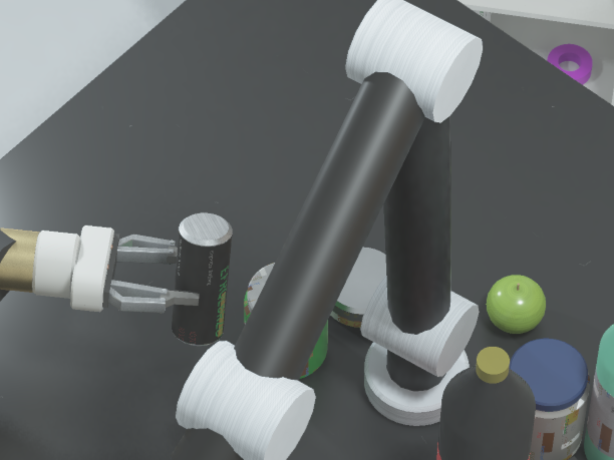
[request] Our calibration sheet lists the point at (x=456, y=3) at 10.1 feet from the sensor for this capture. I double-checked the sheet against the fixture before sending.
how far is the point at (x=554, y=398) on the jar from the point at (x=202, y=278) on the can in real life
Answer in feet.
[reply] 1.1 feet.
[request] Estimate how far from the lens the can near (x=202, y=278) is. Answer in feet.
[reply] 8.9 feet.
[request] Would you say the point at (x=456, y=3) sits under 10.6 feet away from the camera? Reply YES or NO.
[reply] YES.
